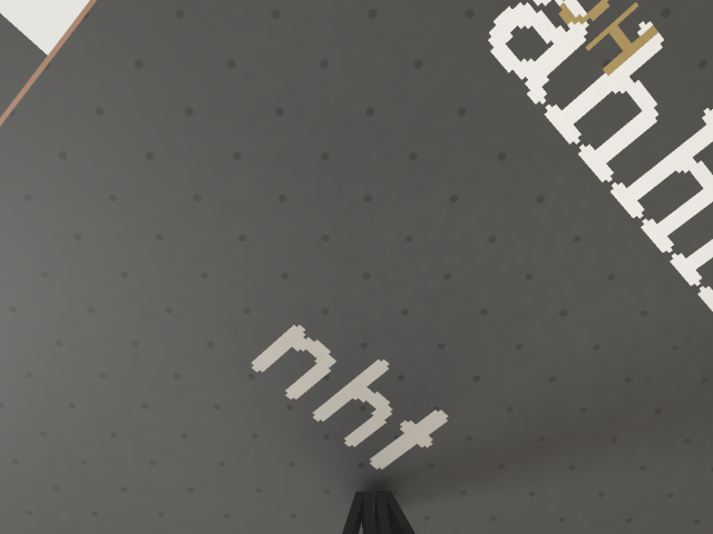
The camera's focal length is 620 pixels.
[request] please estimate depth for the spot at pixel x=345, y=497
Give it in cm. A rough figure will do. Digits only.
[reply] 11
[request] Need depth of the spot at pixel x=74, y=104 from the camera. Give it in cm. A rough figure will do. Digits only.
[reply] 8
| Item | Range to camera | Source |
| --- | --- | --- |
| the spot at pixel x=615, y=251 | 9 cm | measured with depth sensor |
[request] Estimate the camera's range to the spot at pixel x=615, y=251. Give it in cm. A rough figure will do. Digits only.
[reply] 9
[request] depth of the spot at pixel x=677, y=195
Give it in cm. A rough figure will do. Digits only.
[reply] 9
